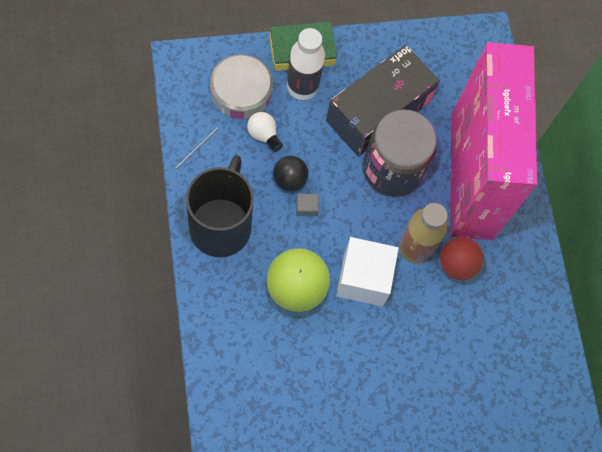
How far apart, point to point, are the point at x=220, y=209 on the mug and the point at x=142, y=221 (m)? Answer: 0.78 metres
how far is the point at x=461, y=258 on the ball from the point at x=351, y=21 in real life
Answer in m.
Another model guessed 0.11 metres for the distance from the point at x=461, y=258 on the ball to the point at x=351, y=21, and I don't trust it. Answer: 1.12 metres
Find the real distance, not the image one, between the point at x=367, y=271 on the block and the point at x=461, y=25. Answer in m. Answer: 0.43 metres
